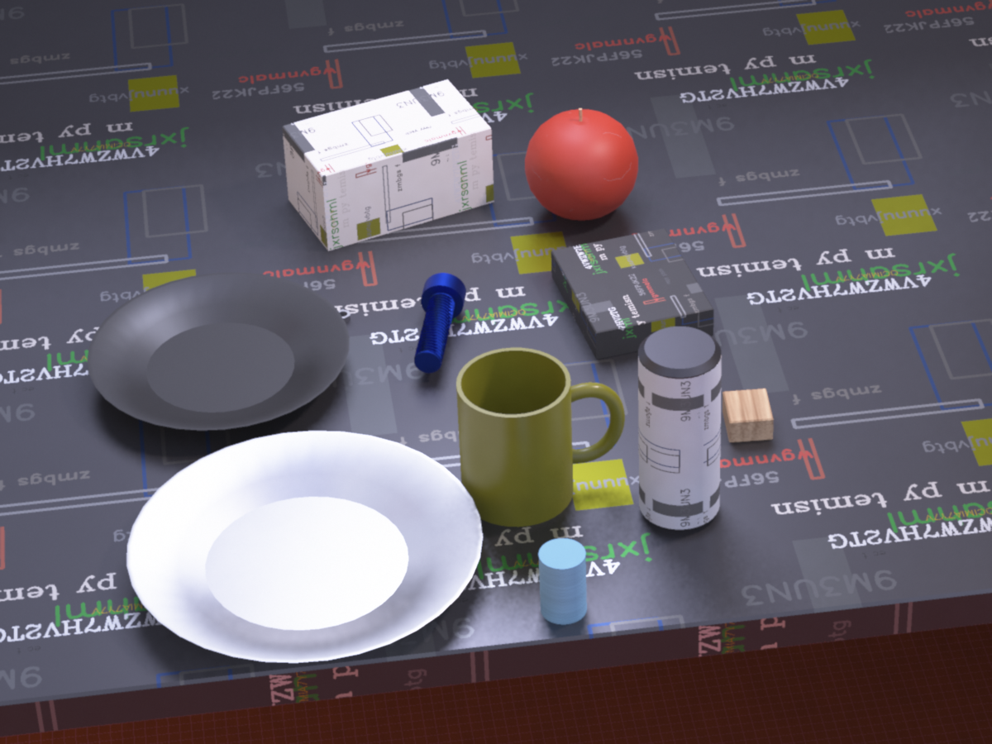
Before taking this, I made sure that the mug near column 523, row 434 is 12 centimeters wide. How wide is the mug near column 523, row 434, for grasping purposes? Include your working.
True size ≈ 12.0 cm, as given
No estimate is needed, so the answer is 12.0 cm.
